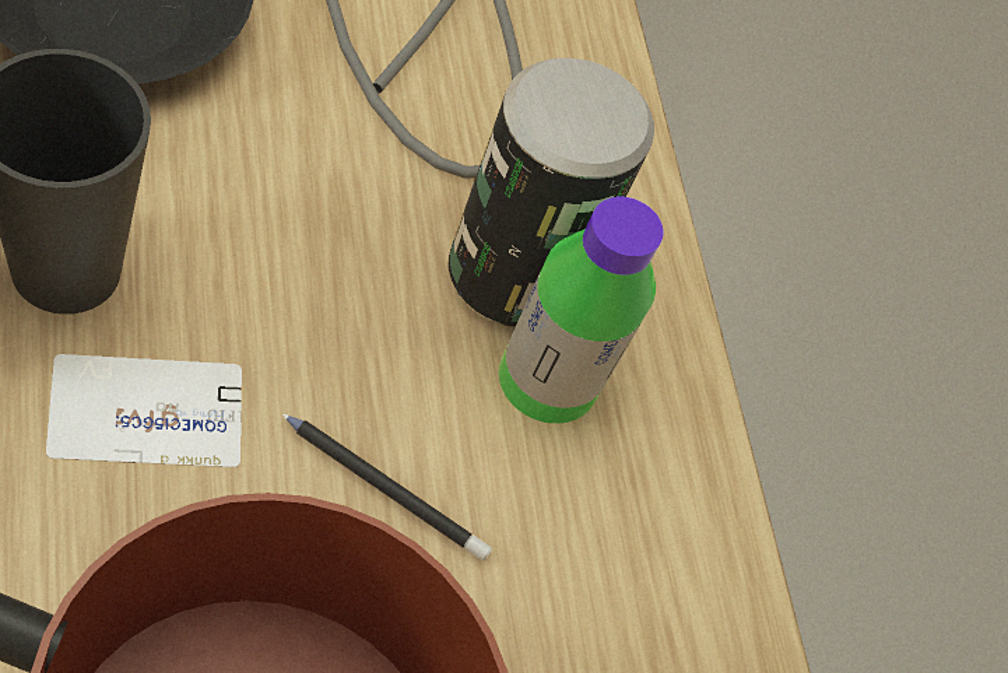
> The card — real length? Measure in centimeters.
8.5
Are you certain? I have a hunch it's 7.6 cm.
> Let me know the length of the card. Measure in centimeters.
8.5
